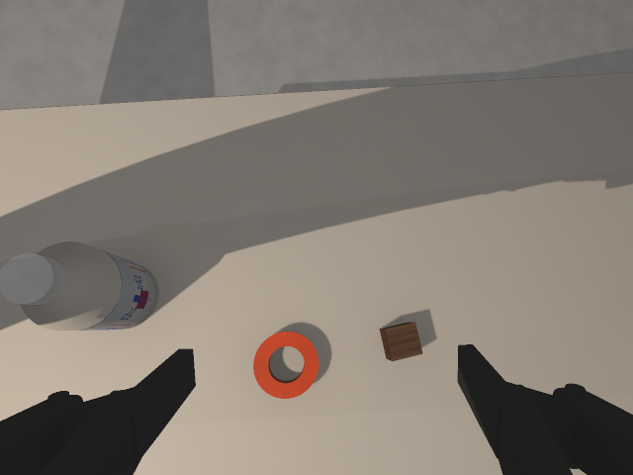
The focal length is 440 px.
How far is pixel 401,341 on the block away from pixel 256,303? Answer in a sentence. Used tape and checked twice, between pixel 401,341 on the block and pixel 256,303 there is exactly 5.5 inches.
As the crow flies, pixel 401,341 on the block to pixel 256,303 is 5.5 inches.
